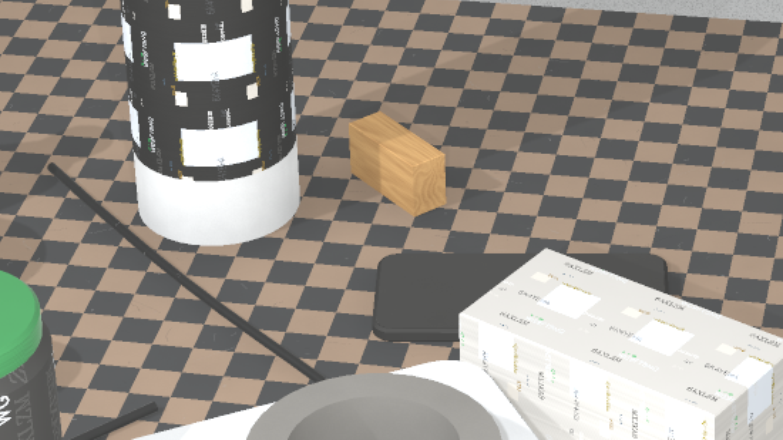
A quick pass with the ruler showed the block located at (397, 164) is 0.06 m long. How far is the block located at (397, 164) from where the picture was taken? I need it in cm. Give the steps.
Actual size = 6.0 cm (given)
Endpoints: (348, 131), (444, 195)
Apparent size = √((444 − 348)² + (195 − 131)²) = 115 px
Focal length ≈ 3090 px
Depth = focal length × actual size / apparent size = 3090 × 6.0 / 115 = 161.2 cm
